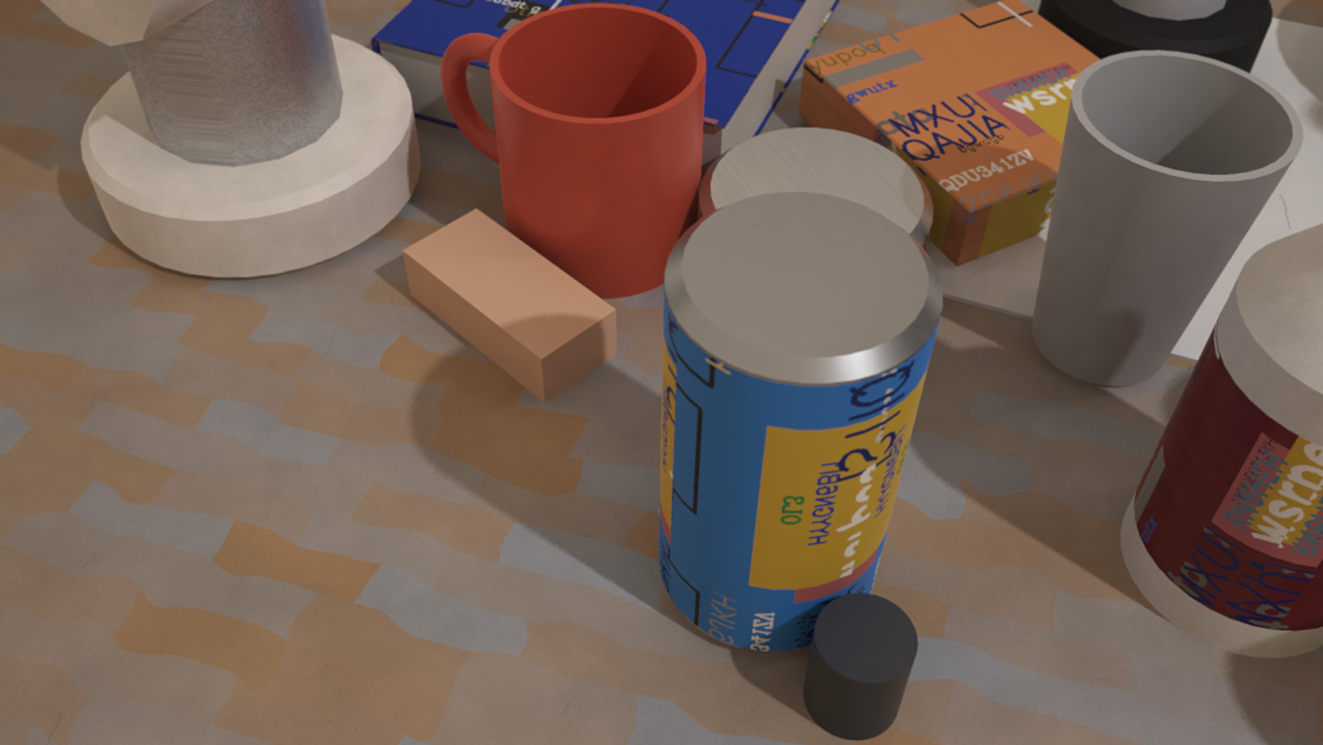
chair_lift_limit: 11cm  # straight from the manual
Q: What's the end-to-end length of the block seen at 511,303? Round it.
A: About 8cm.
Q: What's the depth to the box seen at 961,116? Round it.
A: It's roughly 49cm from the lens.
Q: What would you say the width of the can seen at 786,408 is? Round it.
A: About 6cm across.
